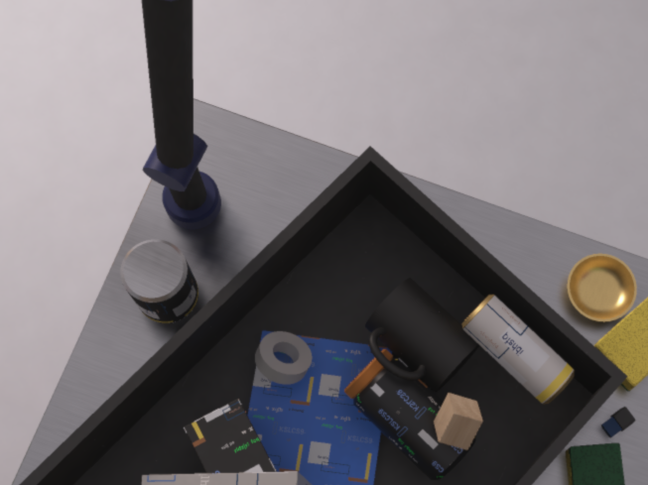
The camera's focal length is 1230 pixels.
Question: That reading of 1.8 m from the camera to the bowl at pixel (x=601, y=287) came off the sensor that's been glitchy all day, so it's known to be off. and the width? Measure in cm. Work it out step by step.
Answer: Depth: about 152.5 cm
Opposite edges: (568, 287), (636, 287)
Span in pixels = 636 - 568 = 68 px
Physical span = depth * span in pixels / focal length = 152.5 * 68 / 1230 = 8.4 cm
